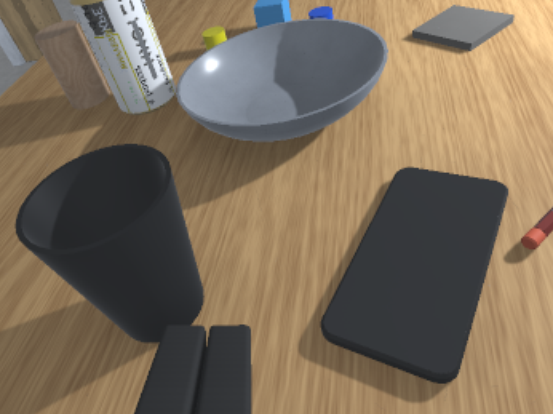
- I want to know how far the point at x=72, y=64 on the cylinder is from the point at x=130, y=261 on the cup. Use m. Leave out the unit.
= 0.363
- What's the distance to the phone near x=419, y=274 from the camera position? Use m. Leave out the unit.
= 0.255
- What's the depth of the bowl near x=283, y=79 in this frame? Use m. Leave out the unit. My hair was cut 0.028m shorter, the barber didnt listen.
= 0.46
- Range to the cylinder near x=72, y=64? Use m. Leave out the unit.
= 0.475
